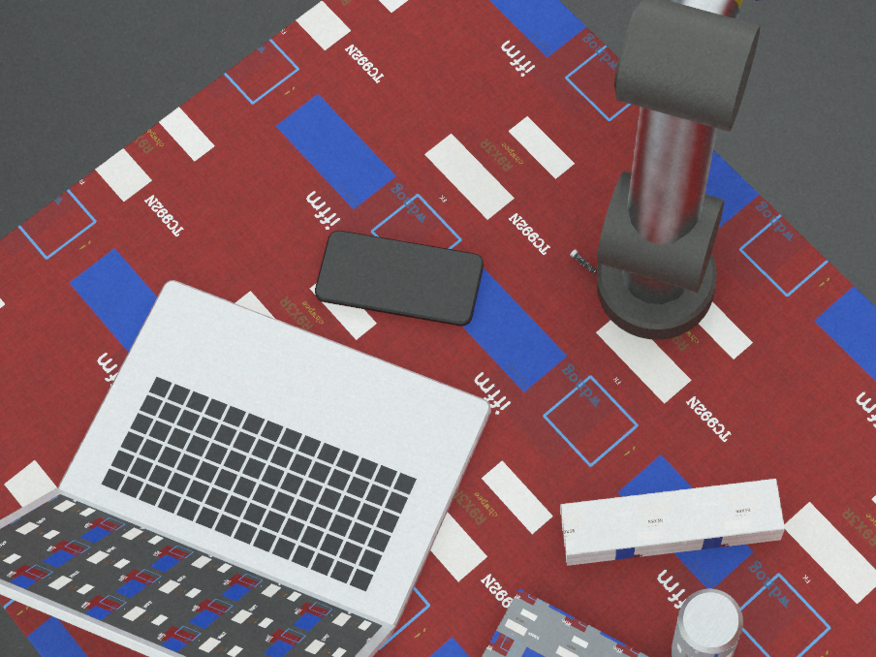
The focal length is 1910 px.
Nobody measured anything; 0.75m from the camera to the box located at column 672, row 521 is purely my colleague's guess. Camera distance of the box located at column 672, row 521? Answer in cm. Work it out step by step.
Real size: about 19.3 cm
Opposite edges: (563, 535), (780, 508)
Size in the image = sqrt((780 - 563)^2 + (535 - 508)^2) = 219 px
Distance from the camera = focal length * real size / size in the image = 1910 * 19.3 / 219 = 168.3 cm
